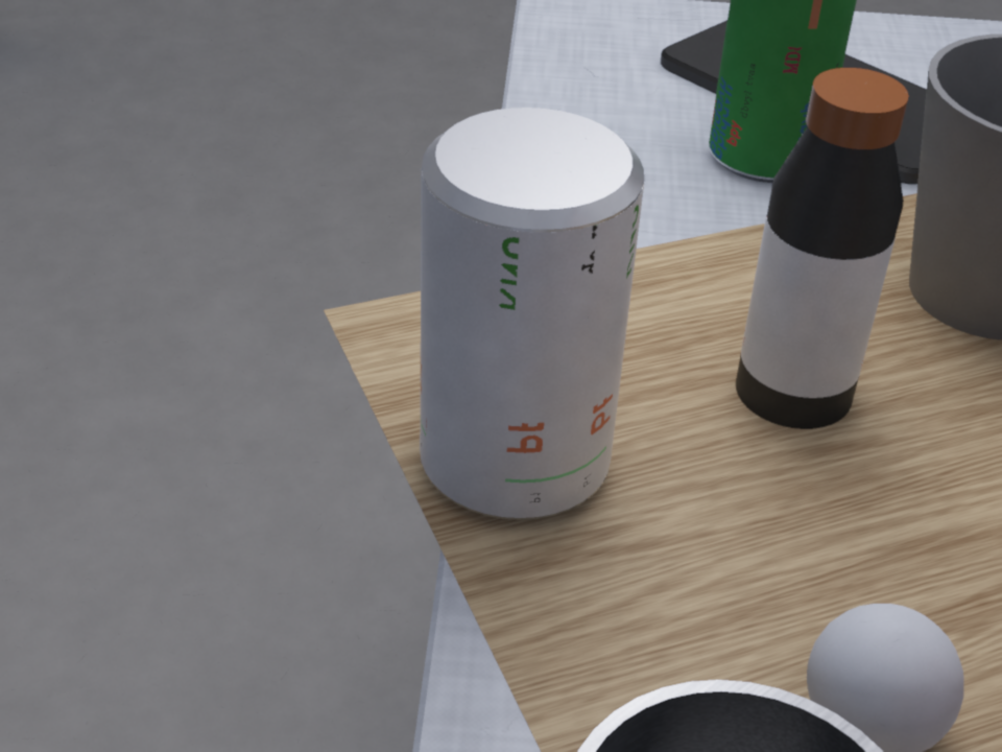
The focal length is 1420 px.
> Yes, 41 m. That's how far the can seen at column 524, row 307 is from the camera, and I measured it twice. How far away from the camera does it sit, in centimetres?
41 m can't be right. It looks like about 41.3 centimetres.
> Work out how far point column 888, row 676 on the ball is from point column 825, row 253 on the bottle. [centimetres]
14.9 centimetres
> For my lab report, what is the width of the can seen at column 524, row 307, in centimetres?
6.4 centimetres
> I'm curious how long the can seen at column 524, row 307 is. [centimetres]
13.2 centimetres
